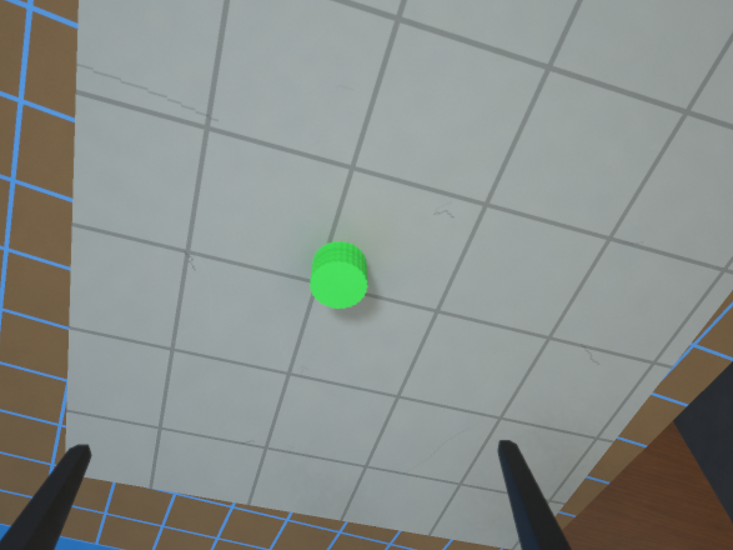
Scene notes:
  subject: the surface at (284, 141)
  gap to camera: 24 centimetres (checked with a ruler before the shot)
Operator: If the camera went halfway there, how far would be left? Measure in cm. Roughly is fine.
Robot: 12 centimetres.
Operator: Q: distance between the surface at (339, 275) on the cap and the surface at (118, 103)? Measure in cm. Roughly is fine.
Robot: 11 centimetres.
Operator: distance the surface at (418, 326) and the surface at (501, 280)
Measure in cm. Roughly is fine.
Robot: 5 centimetres.
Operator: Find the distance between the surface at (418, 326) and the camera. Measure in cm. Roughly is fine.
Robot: 29 centimetres.
